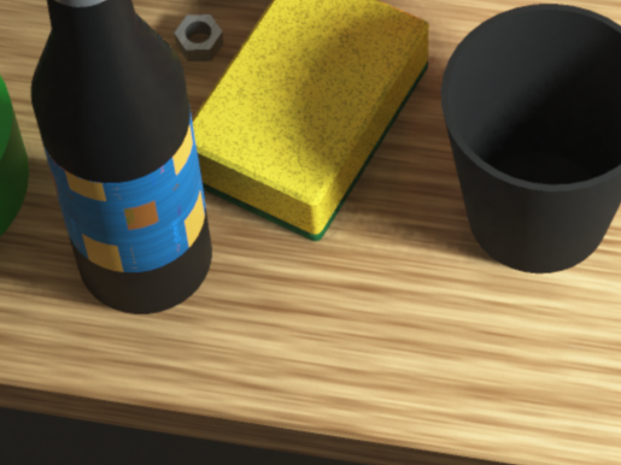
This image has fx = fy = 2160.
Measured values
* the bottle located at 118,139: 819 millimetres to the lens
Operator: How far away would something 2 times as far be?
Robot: 1638 millimetres
